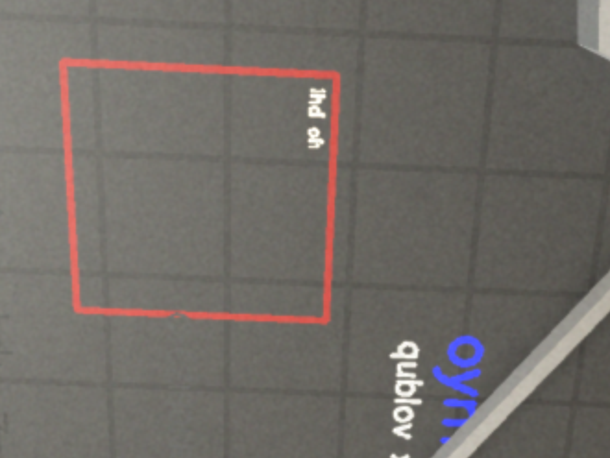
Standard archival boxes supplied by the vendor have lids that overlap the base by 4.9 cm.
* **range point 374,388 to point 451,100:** 7.1 cm
